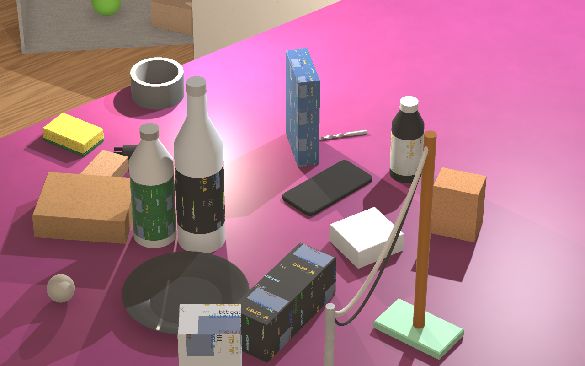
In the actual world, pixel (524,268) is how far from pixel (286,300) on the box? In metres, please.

0.41 metres.

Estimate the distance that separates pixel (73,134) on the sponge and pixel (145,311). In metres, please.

0.46 metres.

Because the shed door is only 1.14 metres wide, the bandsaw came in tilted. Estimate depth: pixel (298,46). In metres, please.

3.3 metres.

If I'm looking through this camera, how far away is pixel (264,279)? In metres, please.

2.65 metres.

